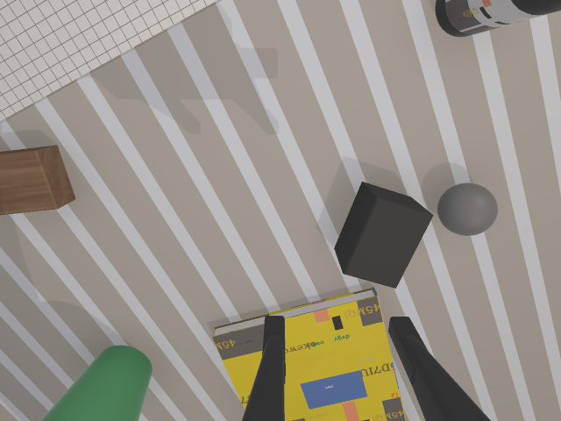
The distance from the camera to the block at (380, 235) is 9.7 inches.
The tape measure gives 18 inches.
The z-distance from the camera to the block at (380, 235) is 18 inches.
